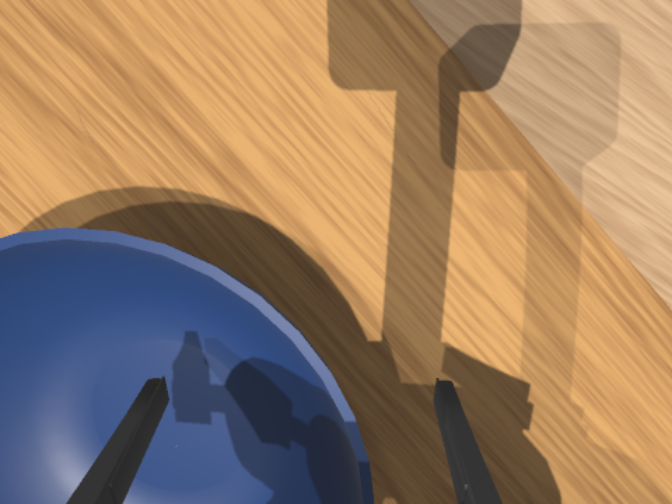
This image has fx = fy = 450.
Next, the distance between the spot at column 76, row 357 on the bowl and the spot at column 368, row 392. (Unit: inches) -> 4.2
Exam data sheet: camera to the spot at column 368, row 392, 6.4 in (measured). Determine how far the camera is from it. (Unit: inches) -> 6.4
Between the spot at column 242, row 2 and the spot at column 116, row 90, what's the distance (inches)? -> 2
